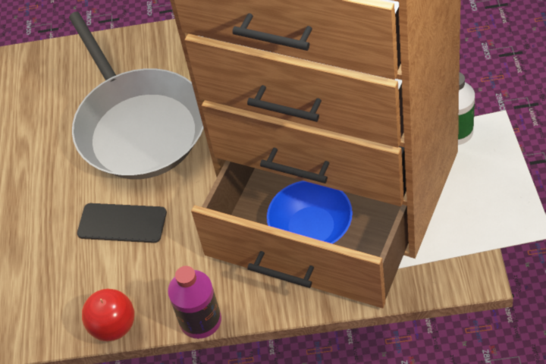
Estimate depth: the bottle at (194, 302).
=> approx. 1.73 meters
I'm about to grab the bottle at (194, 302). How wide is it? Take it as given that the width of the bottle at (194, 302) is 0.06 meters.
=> 0.06 meters
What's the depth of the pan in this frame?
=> approx. 1.93 meters
